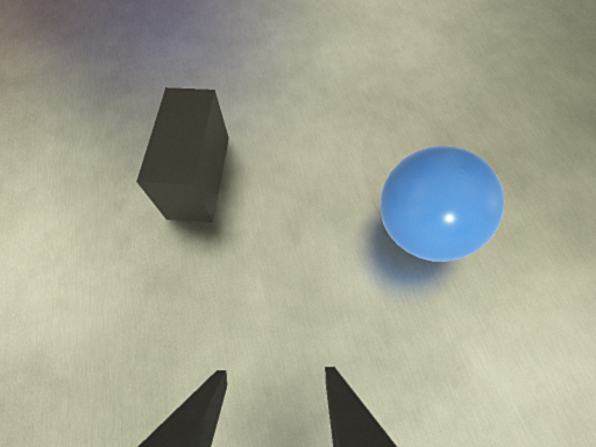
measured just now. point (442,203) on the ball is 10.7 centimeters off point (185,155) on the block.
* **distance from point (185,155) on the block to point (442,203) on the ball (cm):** 10.7
